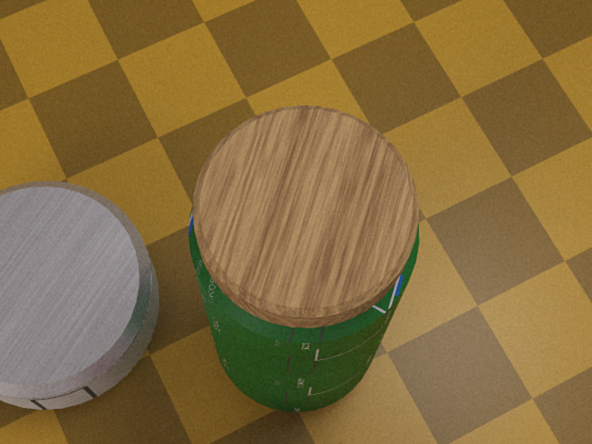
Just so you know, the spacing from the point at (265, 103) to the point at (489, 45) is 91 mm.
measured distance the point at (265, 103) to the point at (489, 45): 91 mm
